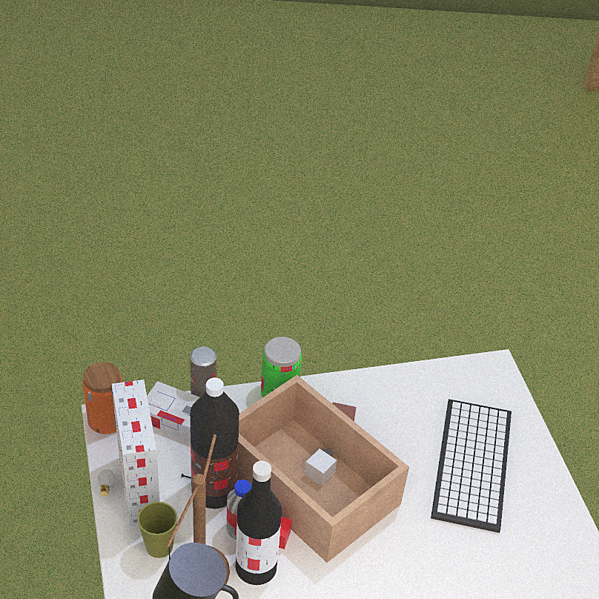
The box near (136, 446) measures 0.06 metres across.
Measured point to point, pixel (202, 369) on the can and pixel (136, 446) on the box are 0.32 metres apart.
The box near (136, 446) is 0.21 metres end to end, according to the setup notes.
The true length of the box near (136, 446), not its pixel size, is 0.21 metres.
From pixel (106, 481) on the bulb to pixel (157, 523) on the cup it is 0.13 metres.
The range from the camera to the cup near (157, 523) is 1.82 metres.
